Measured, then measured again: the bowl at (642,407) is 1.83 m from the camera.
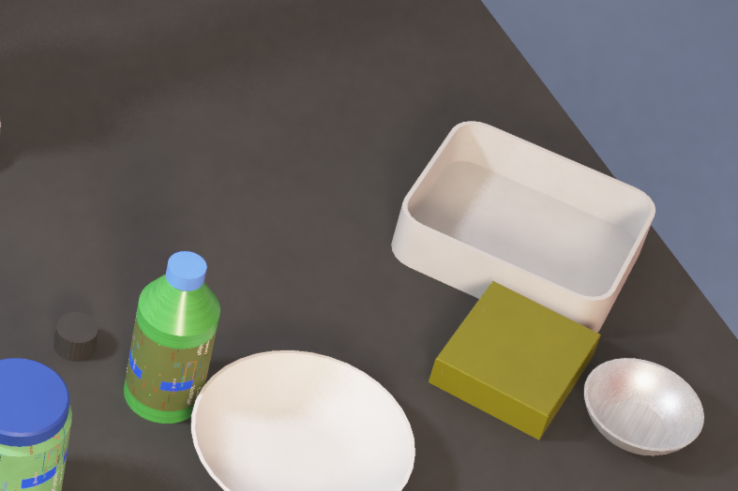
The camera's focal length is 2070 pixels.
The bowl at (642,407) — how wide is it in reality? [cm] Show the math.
Depth = 183.0 cm, as given
Edges: (586, 379), (698, 435)
Size in the image = √((698 - 586)² + (435 - 379)²) = 125 px
Actual size = depth · size in the image / focal length = 183.0 · 125 / 2070 = 11.1 cm
